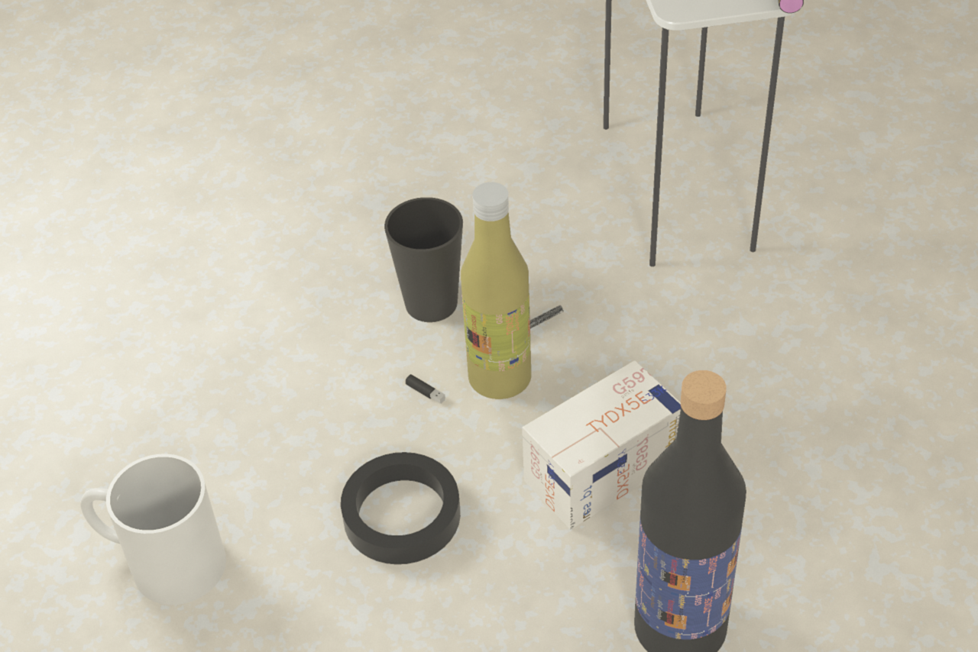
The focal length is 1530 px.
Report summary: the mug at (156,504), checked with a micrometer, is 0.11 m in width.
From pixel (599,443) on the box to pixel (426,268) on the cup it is 0.34 m.
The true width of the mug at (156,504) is 0.11 m.
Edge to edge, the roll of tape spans 0.13 m.
